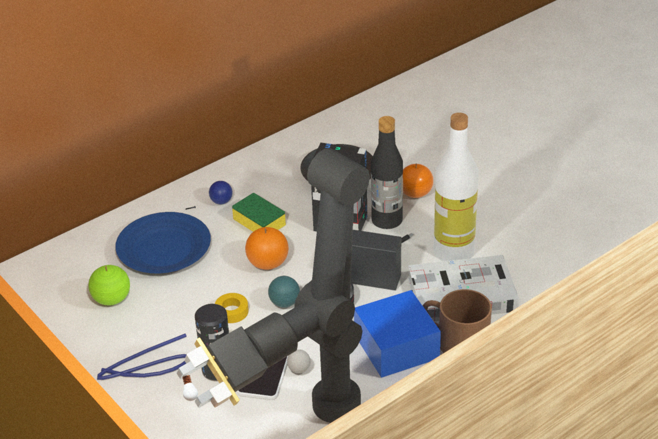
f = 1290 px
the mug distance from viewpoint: 7.3ft.
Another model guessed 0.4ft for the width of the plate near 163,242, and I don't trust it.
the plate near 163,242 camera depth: 8ft.
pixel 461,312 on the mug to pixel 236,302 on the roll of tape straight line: 1.3ft.
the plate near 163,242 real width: 0.6ft.
